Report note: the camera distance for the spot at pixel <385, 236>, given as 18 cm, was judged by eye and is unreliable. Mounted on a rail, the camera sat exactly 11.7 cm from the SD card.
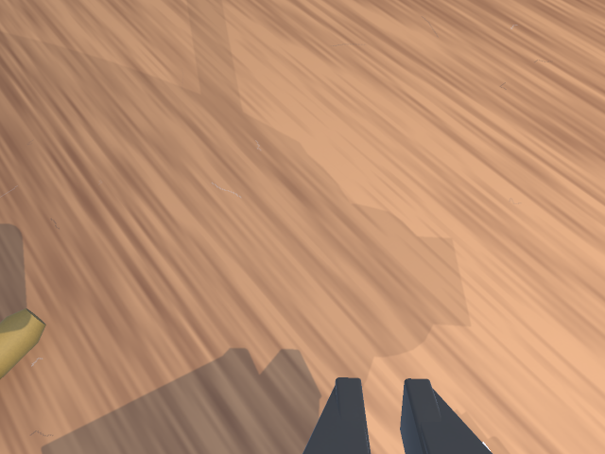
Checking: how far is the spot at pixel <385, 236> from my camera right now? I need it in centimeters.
Roughly 23 cm from the viewpoint.

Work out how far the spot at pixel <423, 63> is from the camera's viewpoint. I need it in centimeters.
About 28.1 cm from the camera.

